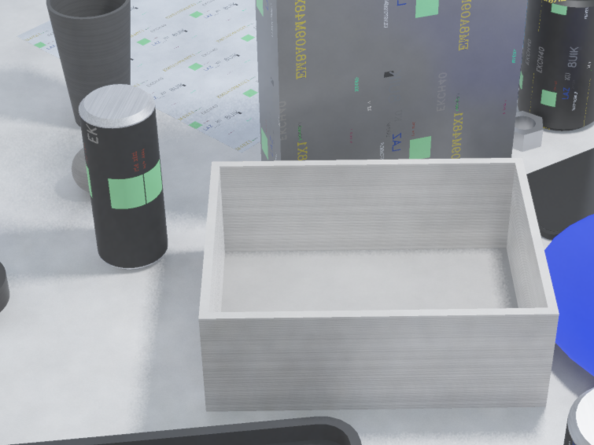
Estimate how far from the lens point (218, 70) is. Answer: 122.6 cm
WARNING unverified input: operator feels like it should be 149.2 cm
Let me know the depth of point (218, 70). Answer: 122.6 cm
